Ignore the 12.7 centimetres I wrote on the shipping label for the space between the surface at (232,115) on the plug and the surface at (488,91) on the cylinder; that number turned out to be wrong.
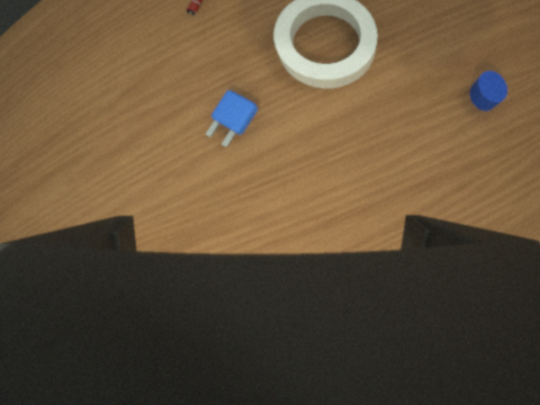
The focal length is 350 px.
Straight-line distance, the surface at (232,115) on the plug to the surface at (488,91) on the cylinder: 26.9 centimetres.
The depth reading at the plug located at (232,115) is 35.5 centimetres.
